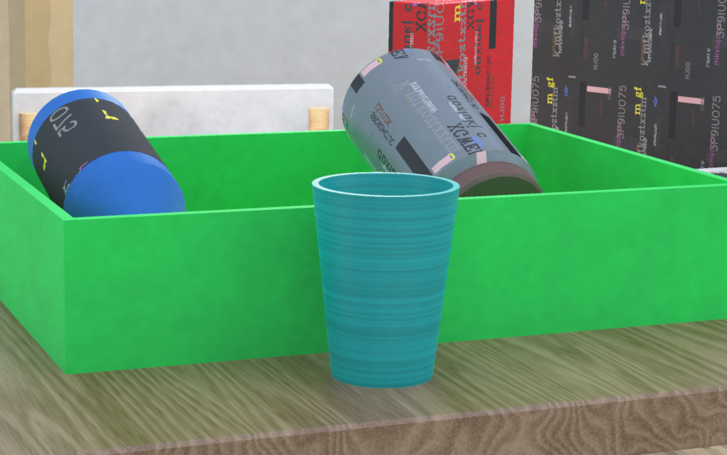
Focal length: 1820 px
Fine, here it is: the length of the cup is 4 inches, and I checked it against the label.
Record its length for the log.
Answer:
4 inches.
